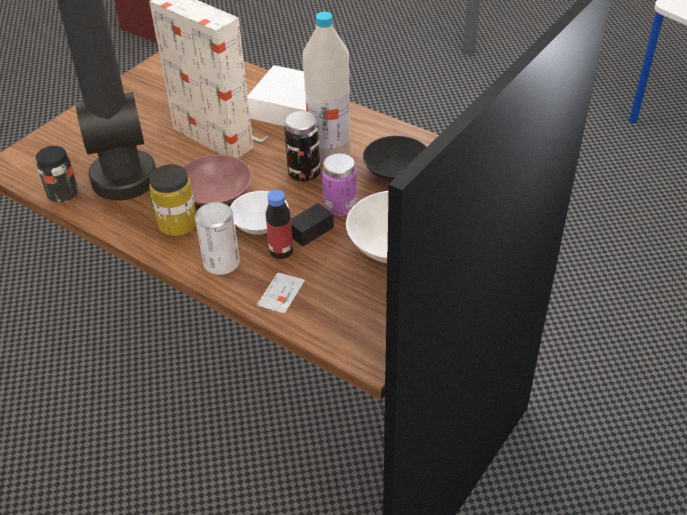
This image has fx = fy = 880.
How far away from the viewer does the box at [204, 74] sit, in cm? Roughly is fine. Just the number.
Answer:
172
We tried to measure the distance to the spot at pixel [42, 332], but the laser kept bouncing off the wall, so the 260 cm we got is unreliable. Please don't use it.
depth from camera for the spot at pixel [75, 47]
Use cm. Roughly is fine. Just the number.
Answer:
156
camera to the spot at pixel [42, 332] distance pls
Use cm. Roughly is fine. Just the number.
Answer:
250
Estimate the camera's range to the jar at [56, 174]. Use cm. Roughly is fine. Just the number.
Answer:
169
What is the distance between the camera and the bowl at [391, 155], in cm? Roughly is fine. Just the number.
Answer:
182
